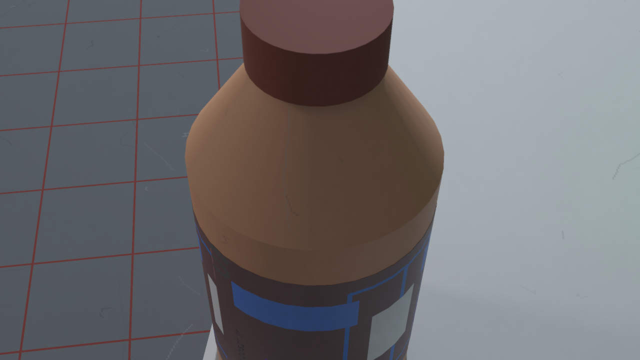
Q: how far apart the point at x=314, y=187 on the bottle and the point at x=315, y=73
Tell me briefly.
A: Roughly 2.5 cm.
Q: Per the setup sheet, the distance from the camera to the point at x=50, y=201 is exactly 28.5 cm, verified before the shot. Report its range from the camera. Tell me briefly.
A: Using the given value, 28.5 cm.
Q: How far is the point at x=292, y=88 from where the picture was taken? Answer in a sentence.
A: It's 14.6 cm away.
